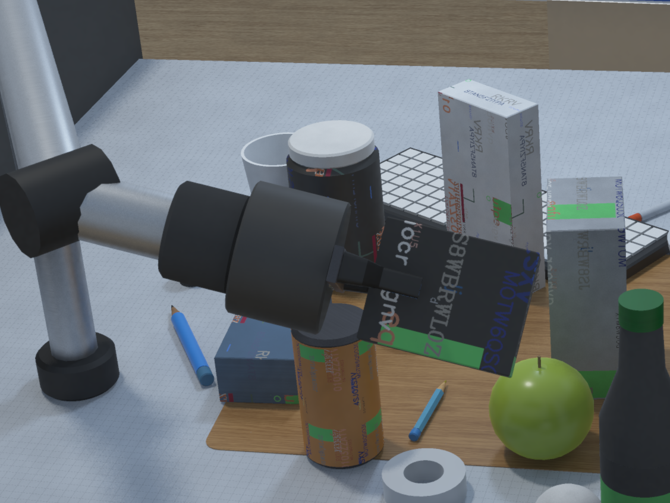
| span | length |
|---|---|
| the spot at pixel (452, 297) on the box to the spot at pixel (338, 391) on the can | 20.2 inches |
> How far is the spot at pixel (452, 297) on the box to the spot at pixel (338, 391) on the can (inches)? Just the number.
20.2
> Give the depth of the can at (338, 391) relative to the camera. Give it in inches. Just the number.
78.6
